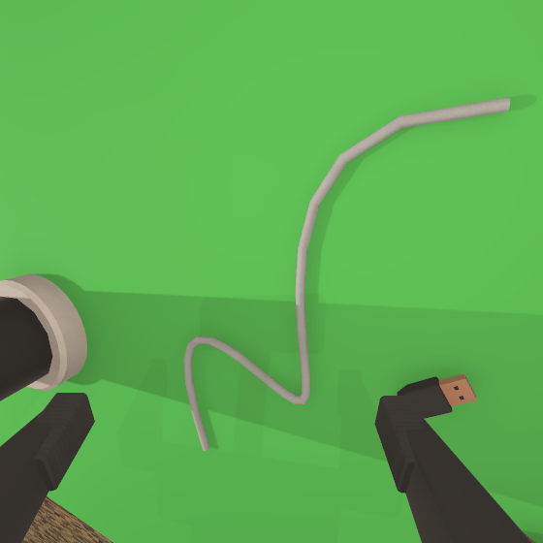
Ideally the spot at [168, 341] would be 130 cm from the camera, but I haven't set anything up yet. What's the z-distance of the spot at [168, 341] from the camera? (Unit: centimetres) ~22.2 cm
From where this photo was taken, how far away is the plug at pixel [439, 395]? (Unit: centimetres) ~15.5 cm
